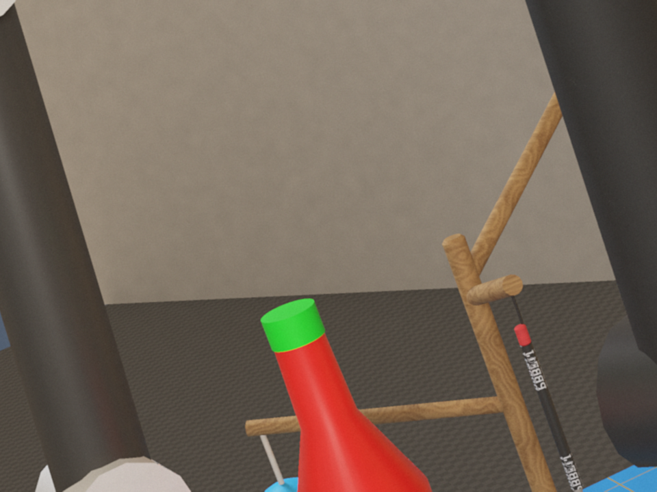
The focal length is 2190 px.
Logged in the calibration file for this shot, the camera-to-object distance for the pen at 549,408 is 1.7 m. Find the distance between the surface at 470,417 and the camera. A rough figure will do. It's 5.2 m away.
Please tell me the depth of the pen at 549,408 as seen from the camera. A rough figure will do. Depth: 1.7 m.
